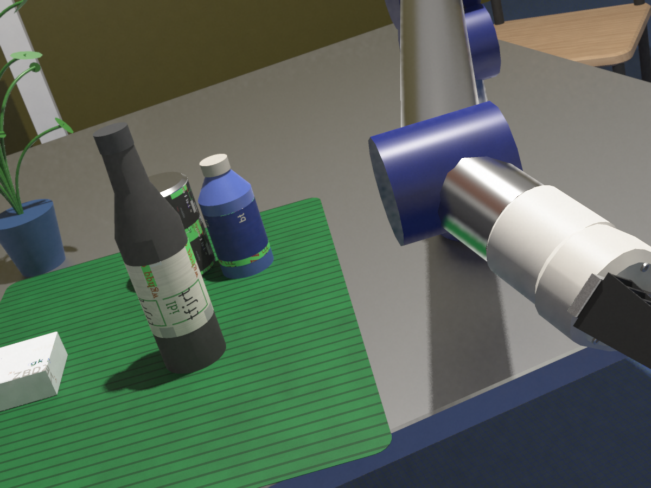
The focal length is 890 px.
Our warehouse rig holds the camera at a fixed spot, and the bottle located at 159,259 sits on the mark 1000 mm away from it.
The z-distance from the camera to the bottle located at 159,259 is 1000 mm.
